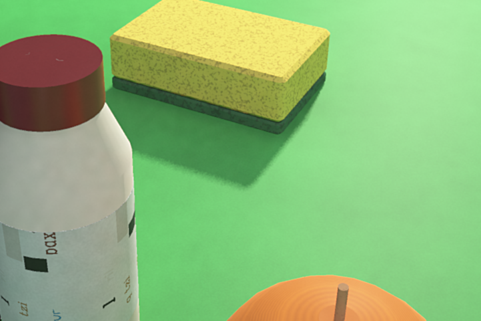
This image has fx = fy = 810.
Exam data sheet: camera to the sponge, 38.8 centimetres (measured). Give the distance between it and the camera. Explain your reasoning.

Depth = 38.8 cm (as stated)
Answer: 38.8 cm
